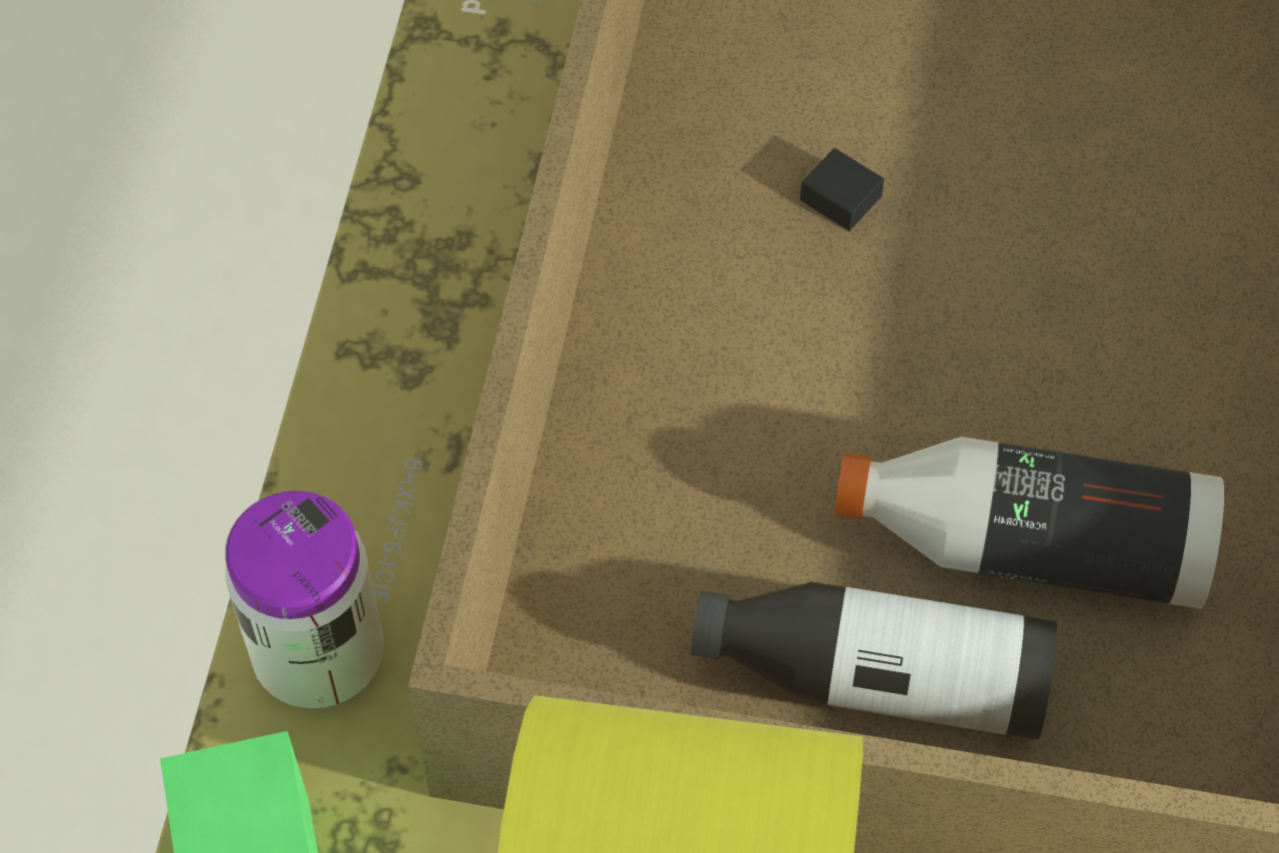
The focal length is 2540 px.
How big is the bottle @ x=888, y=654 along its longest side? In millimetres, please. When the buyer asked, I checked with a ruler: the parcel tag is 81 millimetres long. 161 millimetres.
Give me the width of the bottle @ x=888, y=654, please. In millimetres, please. 53 millimetres.
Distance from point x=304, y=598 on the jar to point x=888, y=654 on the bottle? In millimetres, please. 259 millimetres.
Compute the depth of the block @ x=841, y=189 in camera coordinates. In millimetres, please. 1300 millimetres.
